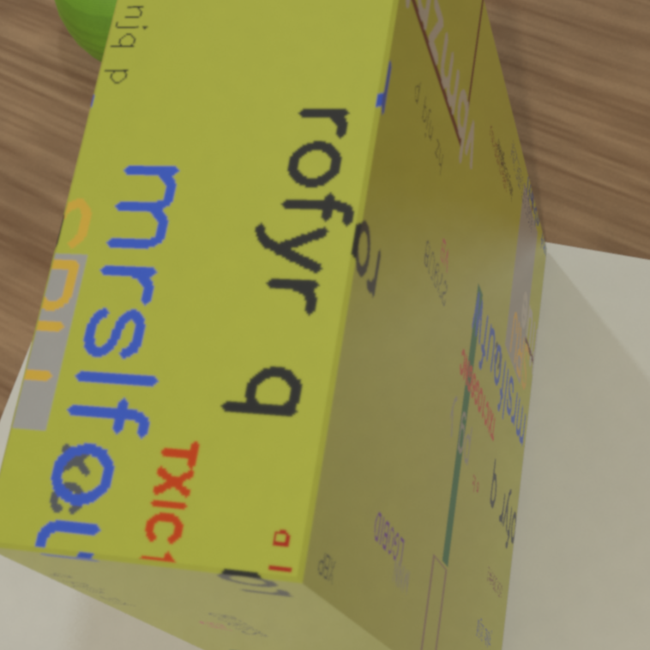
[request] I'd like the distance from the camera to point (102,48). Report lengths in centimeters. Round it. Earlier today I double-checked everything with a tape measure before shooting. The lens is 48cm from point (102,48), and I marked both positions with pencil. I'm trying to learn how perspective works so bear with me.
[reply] 48
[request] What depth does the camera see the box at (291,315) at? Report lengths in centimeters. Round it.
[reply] 22
